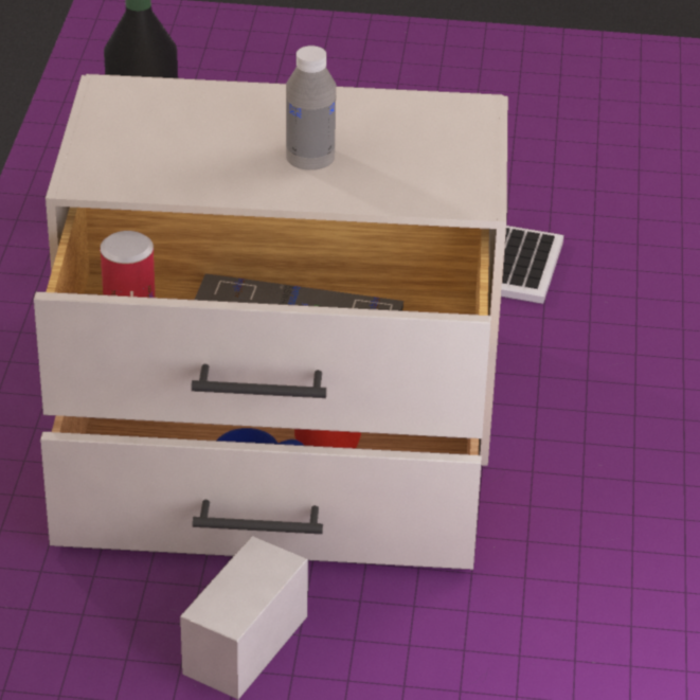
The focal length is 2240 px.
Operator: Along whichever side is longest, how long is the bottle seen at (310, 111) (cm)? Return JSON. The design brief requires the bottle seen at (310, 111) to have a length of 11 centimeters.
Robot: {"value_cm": 13}
